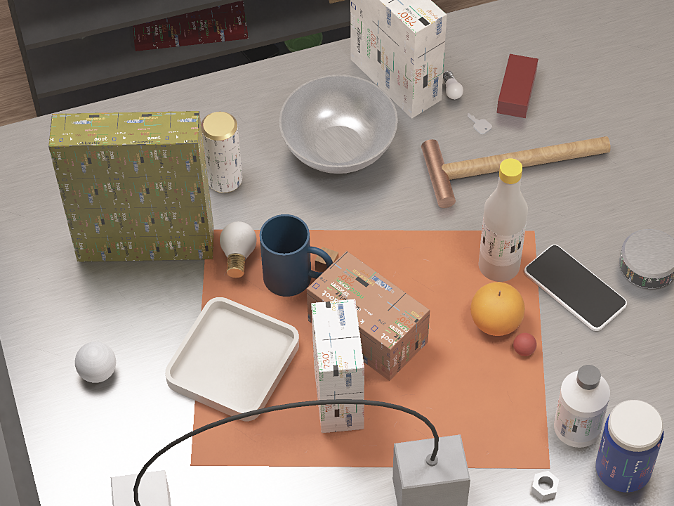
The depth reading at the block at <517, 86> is 8 feet.
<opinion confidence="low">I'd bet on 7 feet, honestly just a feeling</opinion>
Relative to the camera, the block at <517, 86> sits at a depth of 8 feet.
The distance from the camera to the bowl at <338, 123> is 8 feet.
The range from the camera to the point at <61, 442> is 7 feet.
